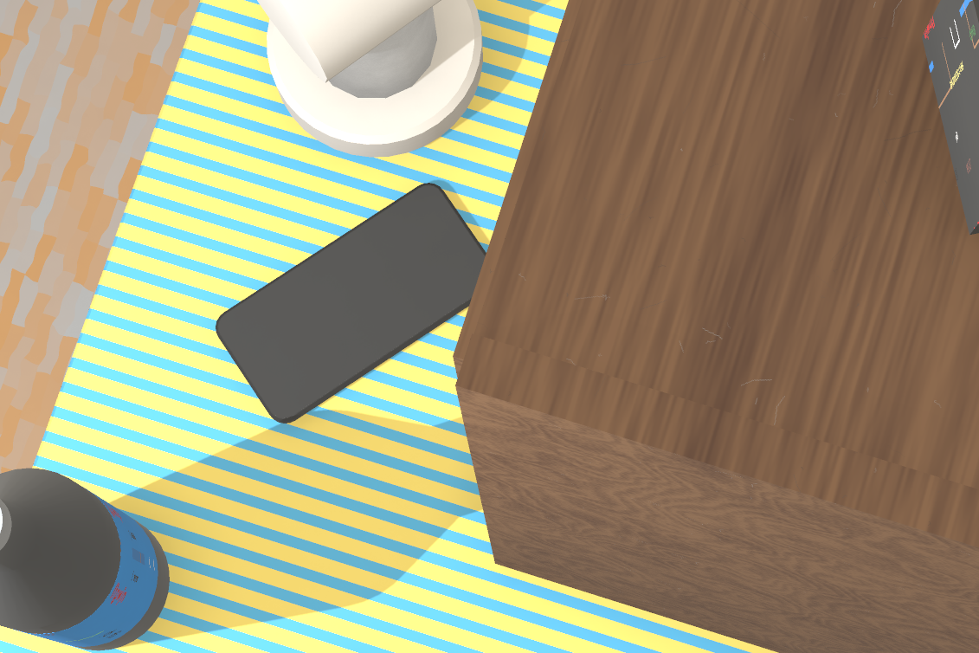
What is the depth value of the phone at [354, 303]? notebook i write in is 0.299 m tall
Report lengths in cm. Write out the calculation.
True size ≈ 7.4 cm
Opposite edges: (321, 248), (392, 356)
Size in the image = √((392 - 321)² + (356 - 248)²) = 129 px
Focal length ≈ 2310 px
Depth = focal length × true size / size in the image = 2310 × 7.4 / 129 = 132.5 cm
